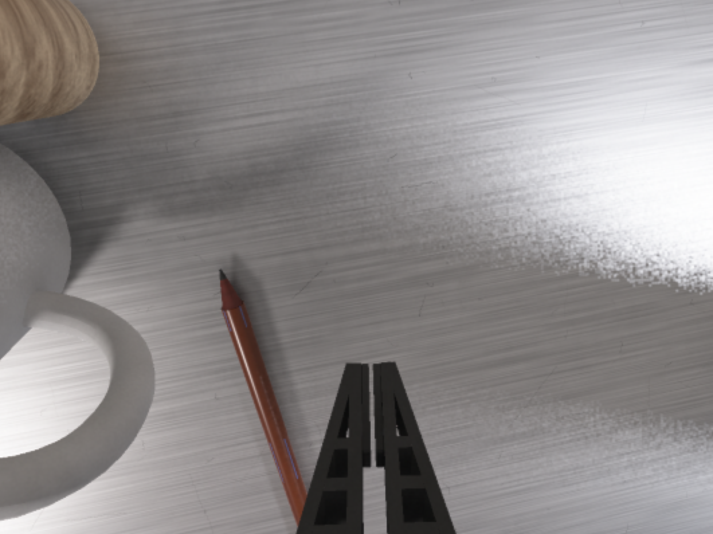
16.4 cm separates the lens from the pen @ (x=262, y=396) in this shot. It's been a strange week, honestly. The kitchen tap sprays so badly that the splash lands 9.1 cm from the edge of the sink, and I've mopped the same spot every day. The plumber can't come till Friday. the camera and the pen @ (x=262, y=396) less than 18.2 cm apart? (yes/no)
Yes.
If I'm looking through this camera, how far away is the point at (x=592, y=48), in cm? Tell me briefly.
The camera is 15.1 cm from the point at (x=592, y=48).
